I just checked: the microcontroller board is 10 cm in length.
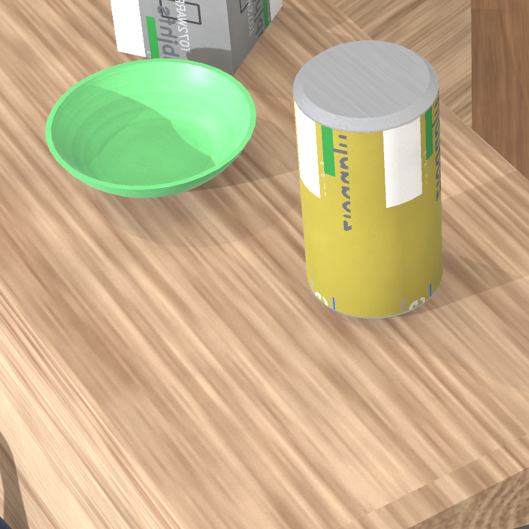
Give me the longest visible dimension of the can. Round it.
13 cm
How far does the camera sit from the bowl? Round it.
116 cm
